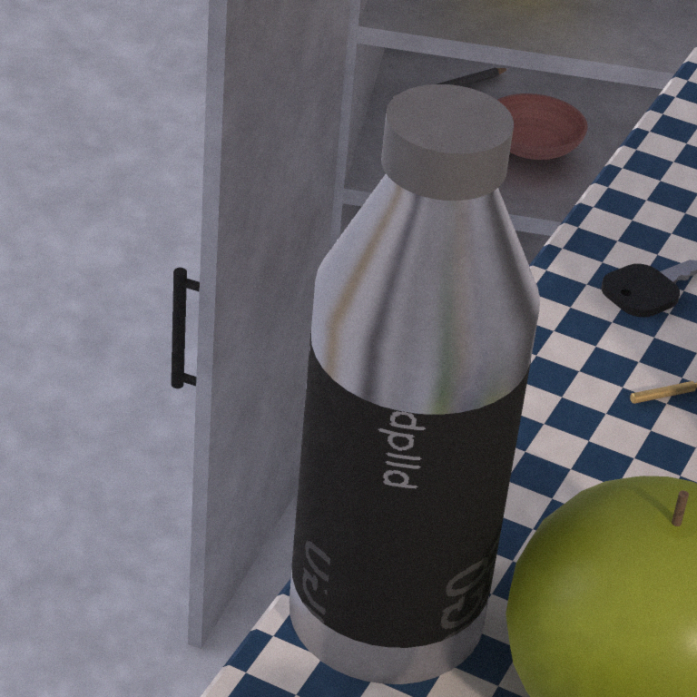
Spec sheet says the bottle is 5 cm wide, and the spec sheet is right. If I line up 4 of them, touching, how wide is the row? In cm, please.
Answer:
20 cm
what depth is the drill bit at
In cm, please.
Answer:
58 cm
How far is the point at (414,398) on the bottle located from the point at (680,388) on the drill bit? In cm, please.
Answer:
18 cm
